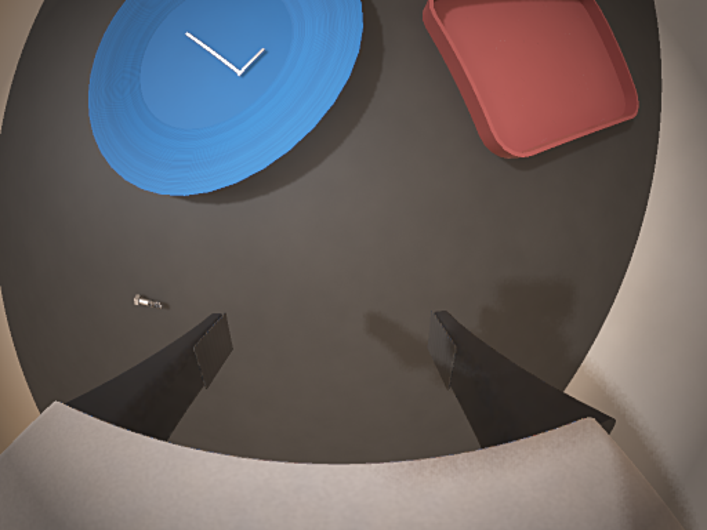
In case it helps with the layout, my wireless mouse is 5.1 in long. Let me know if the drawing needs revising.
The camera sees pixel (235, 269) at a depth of 8.2 in.
